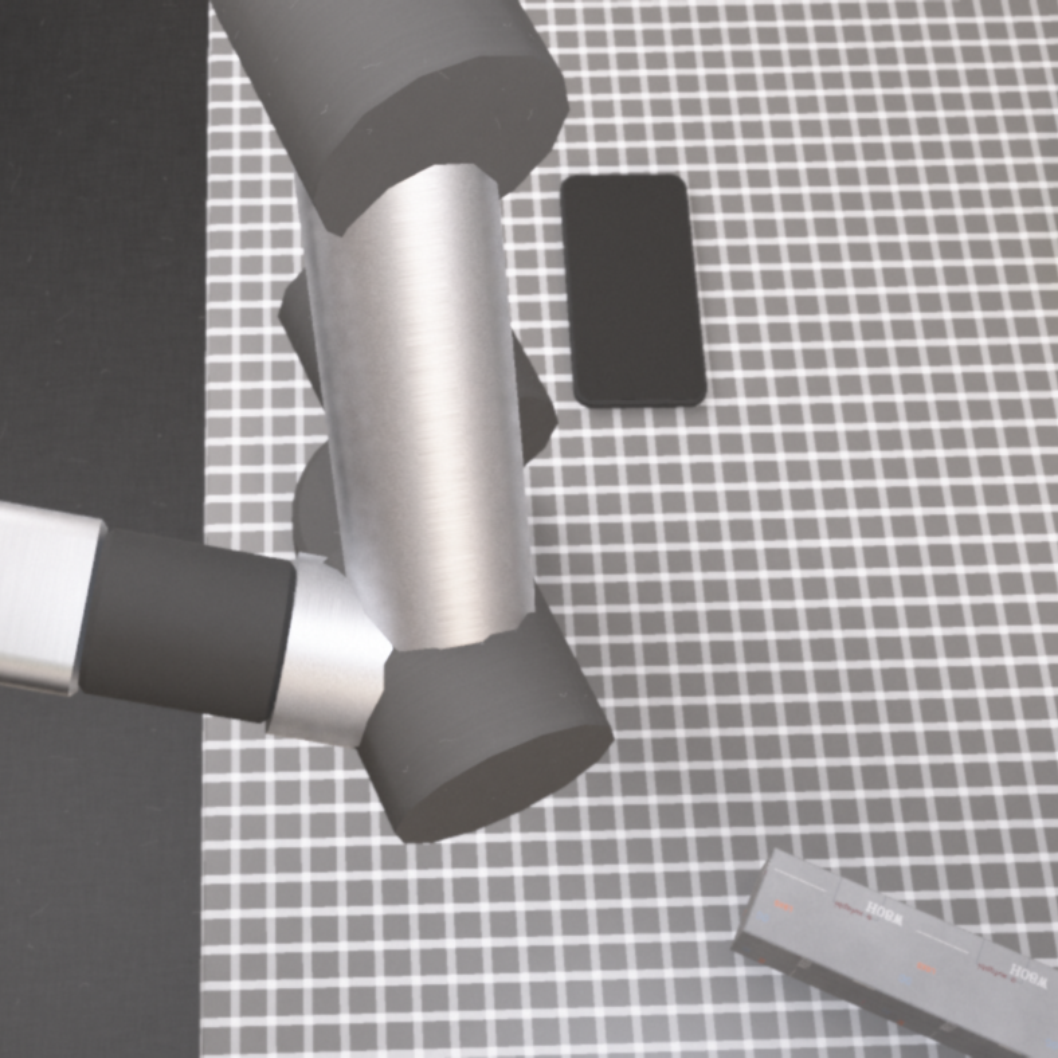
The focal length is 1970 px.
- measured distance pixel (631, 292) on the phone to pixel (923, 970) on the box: 42 cm
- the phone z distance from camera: 115.3 cm
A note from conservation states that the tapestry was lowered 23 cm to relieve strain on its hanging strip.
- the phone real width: 7.6 cm
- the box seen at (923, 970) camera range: 95.1 cm
